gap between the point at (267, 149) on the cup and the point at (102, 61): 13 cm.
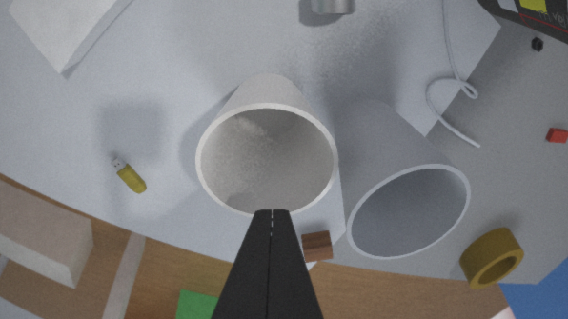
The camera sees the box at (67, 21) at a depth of 12.1 cm.
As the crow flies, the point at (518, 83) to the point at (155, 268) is 172.4 cm.
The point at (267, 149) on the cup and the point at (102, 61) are 13 cm apart.
